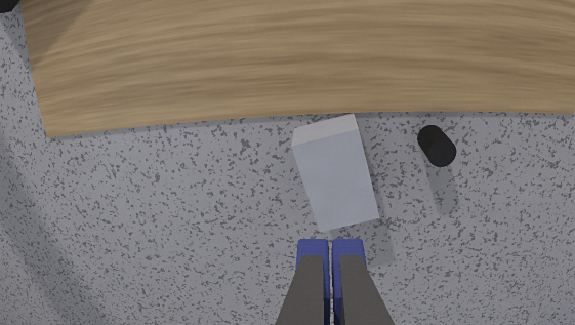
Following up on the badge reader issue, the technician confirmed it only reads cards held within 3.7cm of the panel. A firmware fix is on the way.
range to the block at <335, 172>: 17.4cm
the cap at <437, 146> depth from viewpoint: 16.8cm
